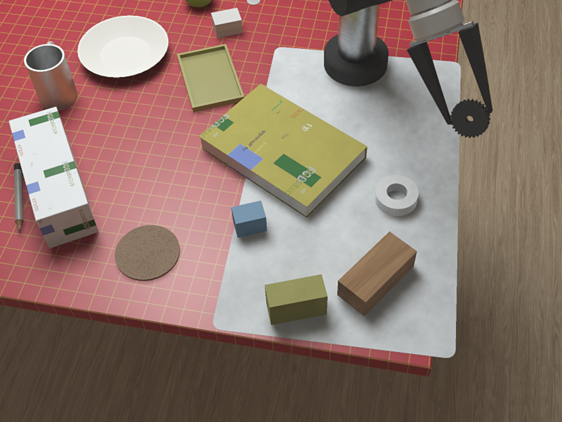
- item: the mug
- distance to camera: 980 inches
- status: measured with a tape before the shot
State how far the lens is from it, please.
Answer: That 980 inches doesn't fit this picture. I'd estimate 49.7 inches.
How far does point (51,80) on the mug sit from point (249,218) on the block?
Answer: About 16.7 inches
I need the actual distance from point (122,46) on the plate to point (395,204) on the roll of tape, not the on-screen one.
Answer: About 23.7 inches
